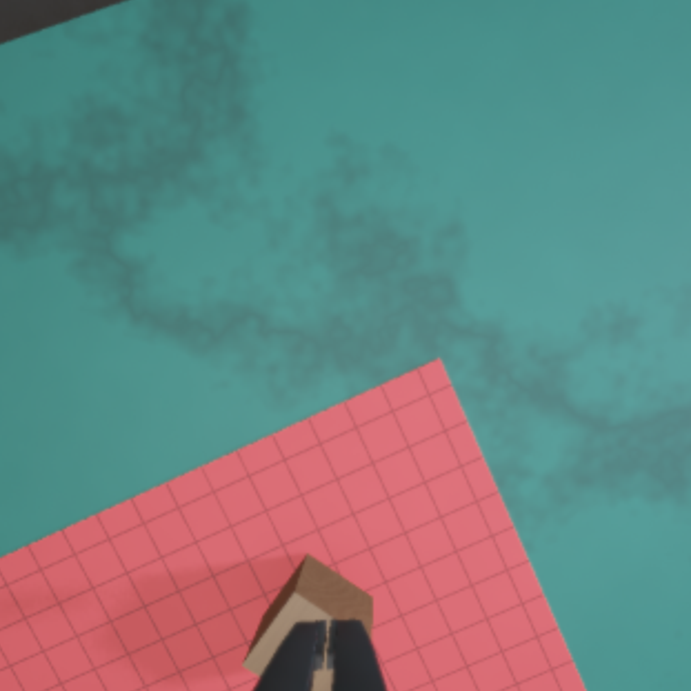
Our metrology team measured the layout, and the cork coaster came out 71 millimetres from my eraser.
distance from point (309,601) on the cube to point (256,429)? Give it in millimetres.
My estimate is 63 millimetres.
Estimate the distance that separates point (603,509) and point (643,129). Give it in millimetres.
Just about 136 millimetres.
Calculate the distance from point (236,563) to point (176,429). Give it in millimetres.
I get 55 millimetres.
